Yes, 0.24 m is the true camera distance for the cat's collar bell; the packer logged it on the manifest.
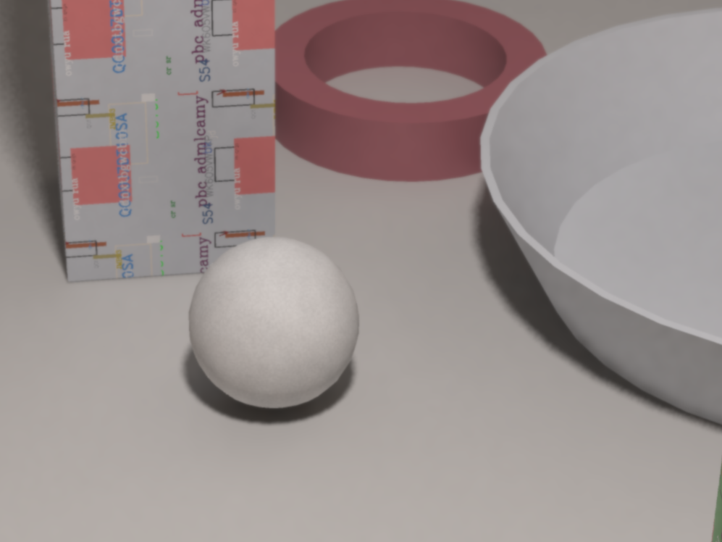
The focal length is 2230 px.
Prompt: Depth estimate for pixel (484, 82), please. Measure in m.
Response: Somewhere near 0.866 m.

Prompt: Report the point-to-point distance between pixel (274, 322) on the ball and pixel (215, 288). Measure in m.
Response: Just about 0.022 m.

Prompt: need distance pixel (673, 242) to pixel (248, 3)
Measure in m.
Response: Around 0.173 m.

